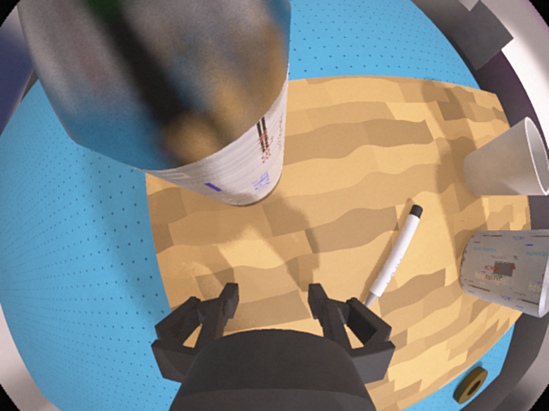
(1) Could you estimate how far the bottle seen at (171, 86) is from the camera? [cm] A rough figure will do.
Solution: Depth: 2 centimeters.
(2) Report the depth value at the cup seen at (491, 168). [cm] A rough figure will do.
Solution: Somewhere near 11 centimeters.
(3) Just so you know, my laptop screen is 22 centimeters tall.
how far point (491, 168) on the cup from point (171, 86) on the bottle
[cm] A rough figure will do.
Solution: Looks like 24 centimeters.
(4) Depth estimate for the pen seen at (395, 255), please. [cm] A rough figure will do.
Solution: Close to 14 centimeters.
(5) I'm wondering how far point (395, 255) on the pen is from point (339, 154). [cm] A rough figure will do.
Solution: roughly 9 centimeters
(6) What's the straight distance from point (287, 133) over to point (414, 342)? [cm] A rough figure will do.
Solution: It comes to 24 centimeters.
